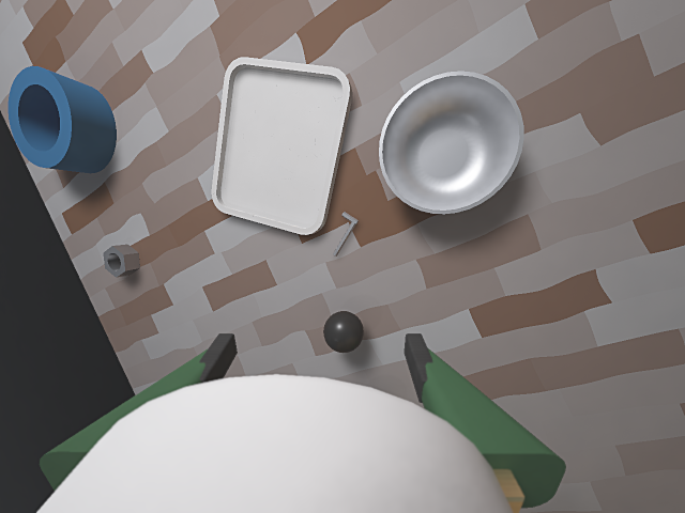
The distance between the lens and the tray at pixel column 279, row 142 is 287 millimeters.
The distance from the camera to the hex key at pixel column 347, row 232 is 280 millimeters.
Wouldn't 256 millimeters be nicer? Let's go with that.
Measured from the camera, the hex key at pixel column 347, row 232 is 280 millimeters away.
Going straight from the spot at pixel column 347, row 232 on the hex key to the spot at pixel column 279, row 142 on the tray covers 123 millimeters.
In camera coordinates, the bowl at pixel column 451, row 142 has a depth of 240 millimeters.
